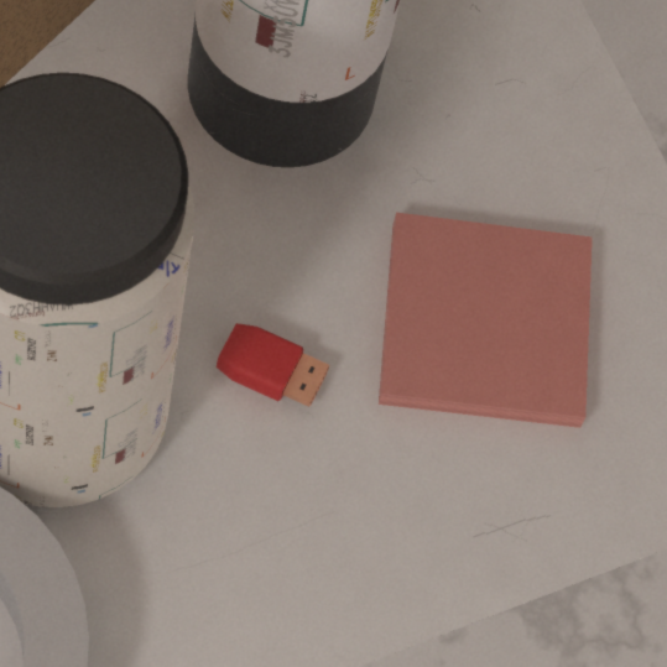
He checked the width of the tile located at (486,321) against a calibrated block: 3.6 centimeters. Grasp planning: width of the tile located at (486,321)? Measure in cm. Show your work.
True span ~ 3.6 cm (your figure)
There's nothing to calculate: the width is 3.6 cm.
